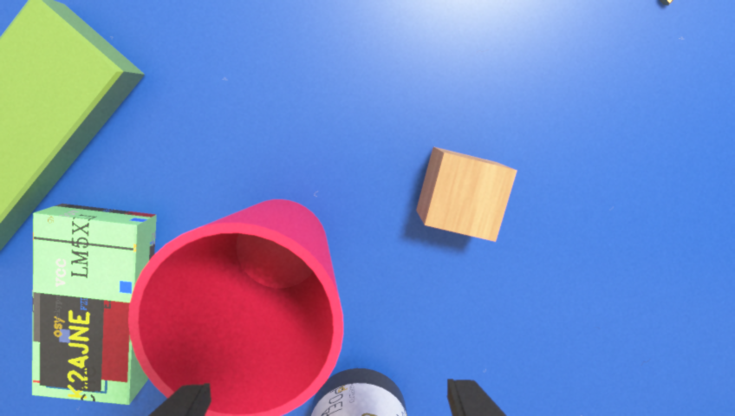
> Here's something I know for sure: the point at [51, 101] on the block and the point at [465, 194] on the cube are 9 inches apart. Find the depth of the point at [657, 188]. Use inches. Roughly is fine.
13
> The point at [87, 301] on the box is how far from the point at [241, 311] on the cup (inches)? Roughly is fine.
4
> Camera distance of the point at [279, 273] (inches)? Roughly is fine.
13
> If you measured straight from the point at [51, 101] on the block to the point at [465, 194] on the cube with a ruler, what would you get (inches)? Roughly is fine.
9
